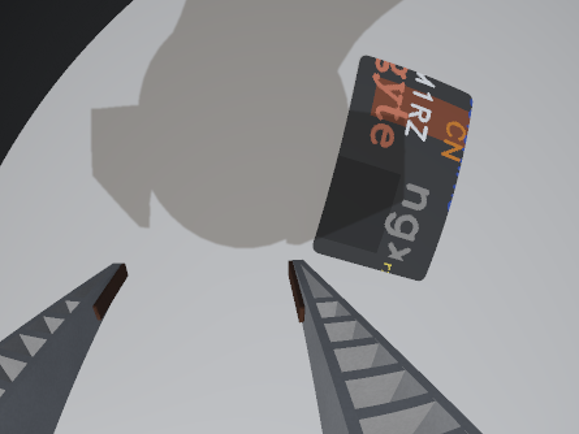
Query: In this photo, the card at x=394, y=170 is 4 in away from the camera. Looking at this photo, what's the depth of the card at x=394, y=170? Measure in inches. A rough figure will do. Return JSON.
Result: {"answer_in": 4}
